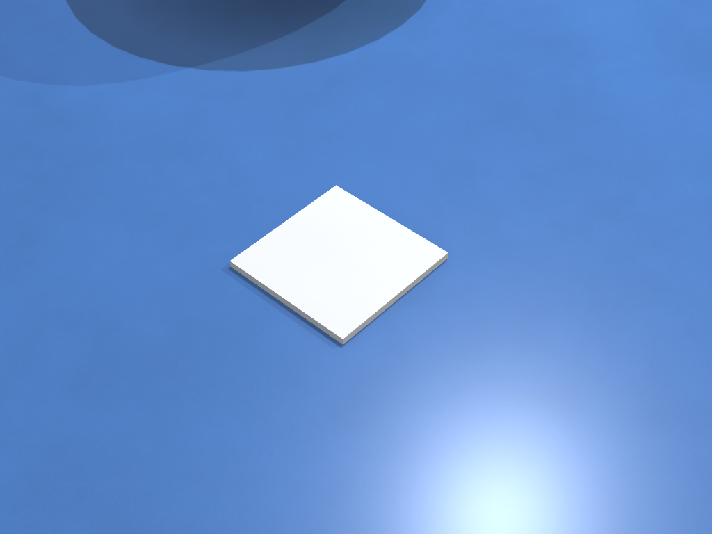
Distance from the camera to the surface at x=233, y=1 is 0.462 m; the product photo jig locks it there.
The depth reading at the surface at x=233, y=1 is 0.462 m.
